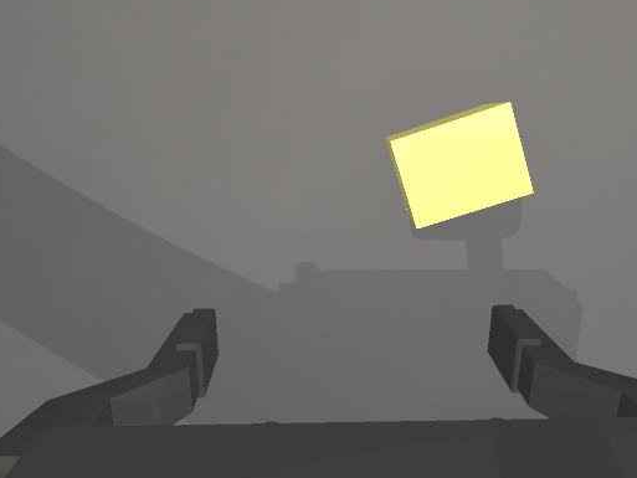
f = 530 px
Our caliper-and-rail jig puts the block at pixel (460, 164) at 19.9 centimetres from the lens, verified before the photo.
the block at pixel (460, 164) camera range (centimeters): 19.9
